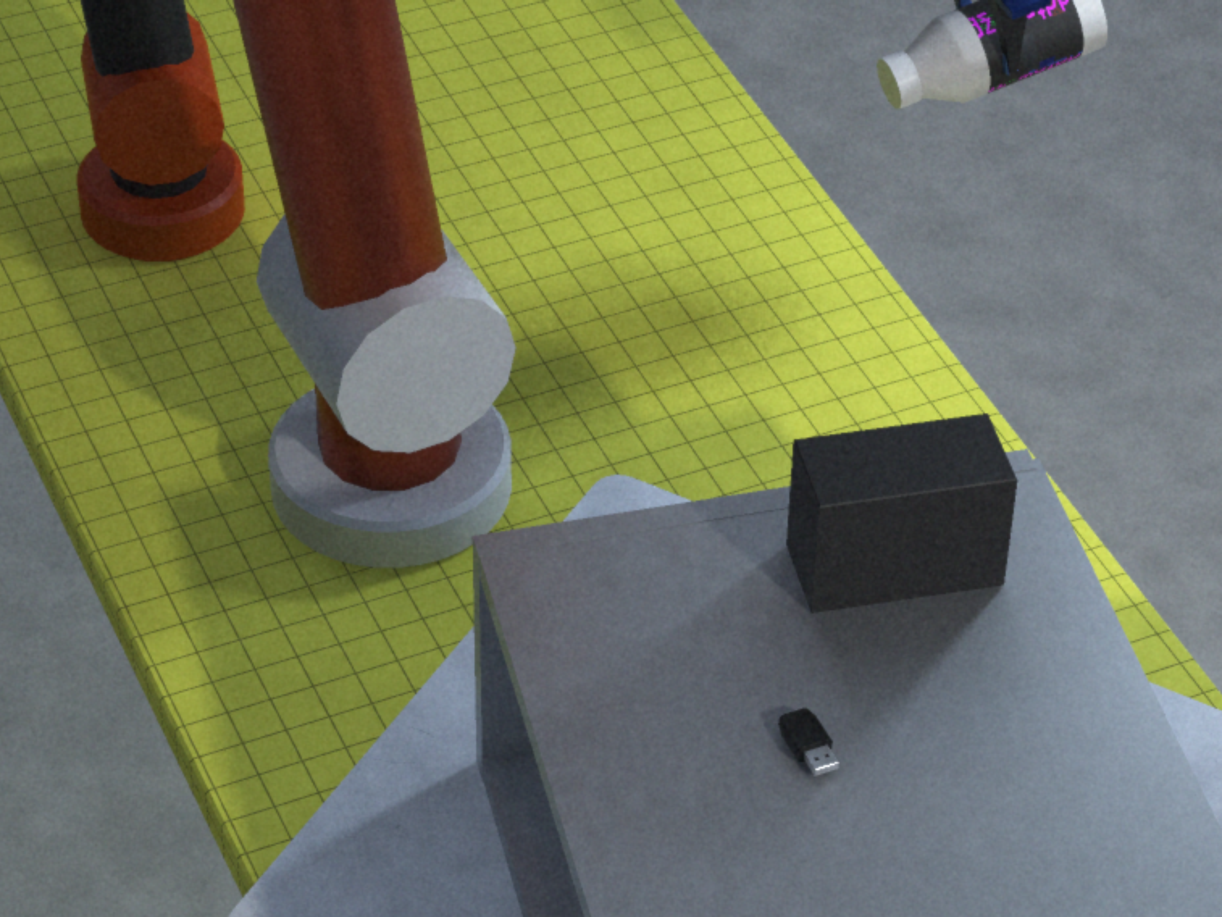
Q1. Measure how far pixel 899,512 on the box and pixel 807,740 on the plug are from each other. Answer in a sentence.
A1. The Euclidean distance from pixel 899,512 on the box to pixel 807,740 on the plug measures 0.12 meters.

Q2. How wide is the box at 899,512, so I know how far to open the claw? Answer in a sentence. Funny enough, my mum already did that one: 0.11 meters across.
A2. For the box at 899,512, the width is 0.11 meters.

